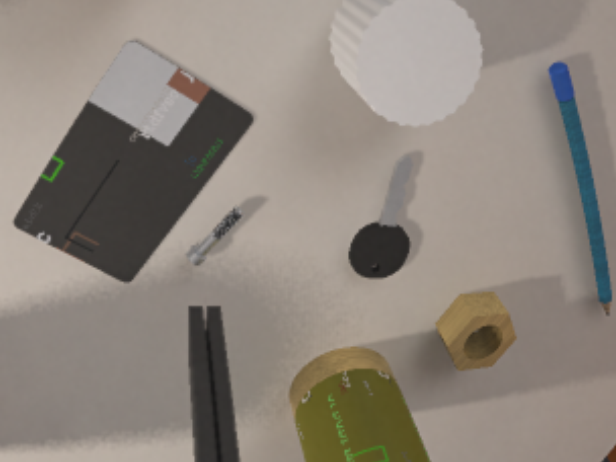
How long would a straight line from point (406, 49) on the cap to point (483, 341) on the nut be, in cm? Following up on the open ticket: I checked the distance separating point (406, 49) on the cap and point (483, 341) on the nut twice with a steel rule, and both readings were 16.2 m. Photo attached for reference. 16.2 m can't be right. It looks like about 16.2 cm.
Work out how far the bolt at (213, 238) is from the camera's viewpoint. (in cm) 25.7 cm
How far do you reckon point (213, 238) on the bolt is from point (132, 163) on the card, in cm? 4.3 cm
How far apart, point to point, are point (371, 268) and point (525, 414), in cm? 15.7 cm
